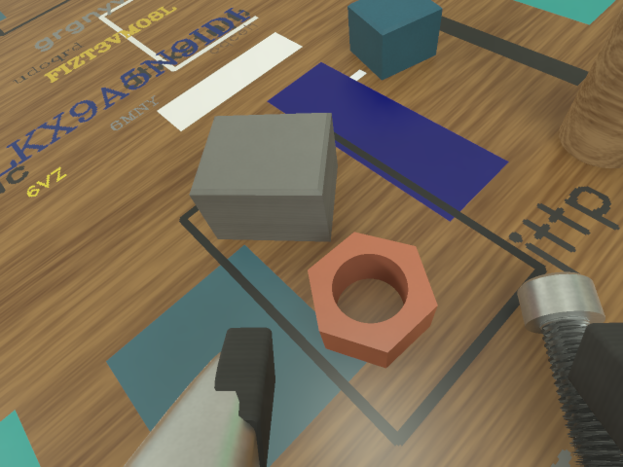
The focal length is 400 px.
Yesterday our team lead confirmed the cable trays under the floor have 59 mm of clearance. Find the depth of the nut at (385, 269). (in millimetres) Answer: 121 mm
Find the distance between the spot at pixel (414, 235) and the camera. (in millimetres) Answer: 137 mm
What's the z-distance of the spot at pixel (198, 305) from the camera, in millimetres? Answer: 134 mm
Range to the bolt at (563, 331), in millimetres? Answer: 101 mm
